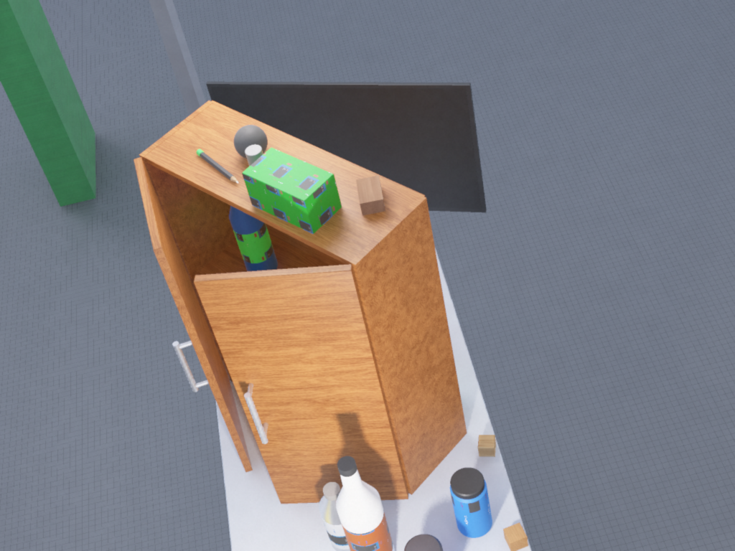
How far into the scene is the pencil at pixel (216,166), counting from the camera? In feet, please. 6.4
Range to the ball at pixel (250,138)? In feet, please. 6.3
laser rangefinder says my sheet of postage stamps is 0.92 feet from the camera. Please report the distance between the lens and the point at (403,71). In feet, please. 14.6
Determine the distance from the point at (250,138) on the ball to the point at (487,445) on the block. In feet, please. 2.4
